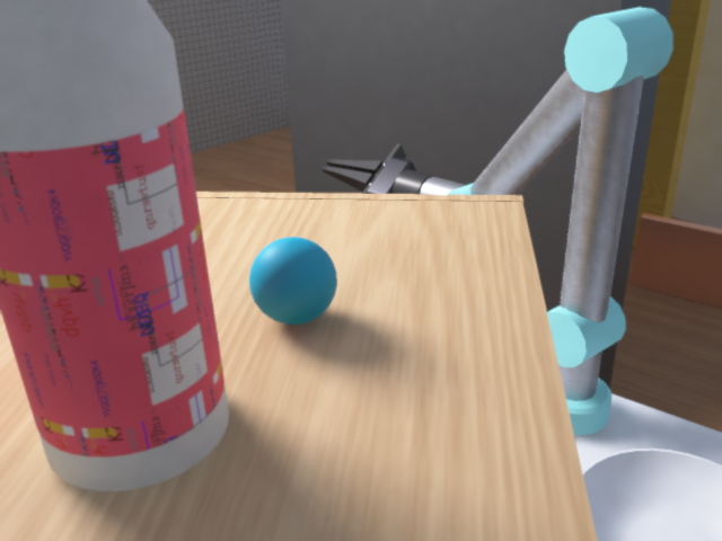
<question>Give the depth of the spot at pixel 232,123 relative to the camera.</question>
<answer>375.9 cm.</answer>
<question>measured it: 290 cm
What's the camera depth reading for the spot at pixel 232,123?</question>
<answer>290 cm.</answer>
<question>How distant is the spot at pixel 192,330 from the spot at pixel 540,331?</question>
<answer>12.3 cm.</answer>
